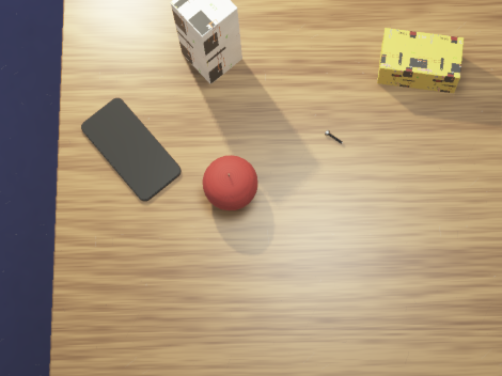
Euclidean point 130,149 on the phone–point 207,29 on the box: 0.26 m
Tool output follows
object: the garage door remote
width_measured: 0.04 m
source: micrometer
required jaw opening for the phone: 0.08 m
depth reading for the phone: 1.84 m
